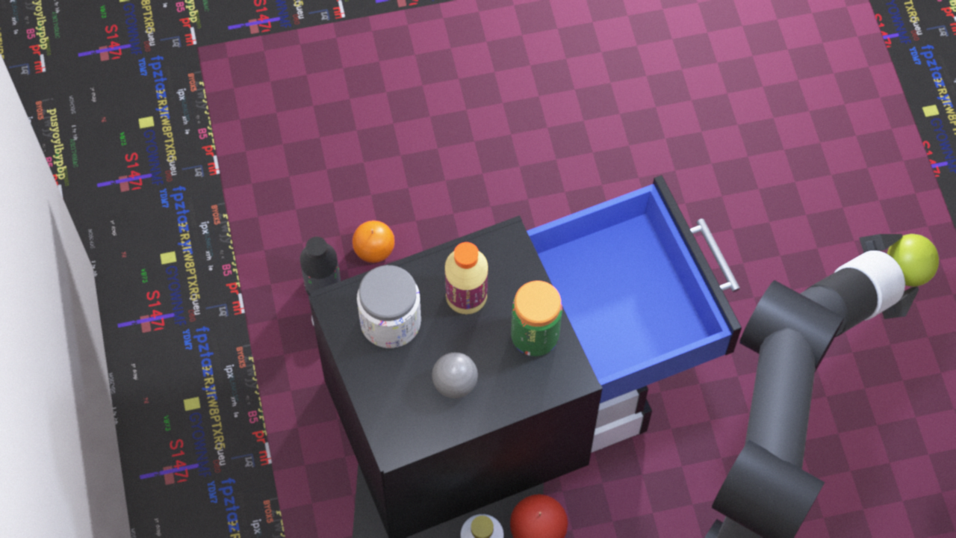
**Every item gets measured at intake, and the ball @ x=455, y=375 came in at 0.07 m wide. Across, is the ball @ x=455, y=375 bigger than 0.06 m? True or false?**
True

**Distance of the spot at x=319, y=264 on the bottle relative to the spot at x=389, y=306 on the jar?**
Approx. 0.45 m

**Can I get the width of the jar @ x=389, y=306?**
Approx. 0.1 m

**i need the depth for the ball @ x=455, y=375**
Approx. 2.8 m

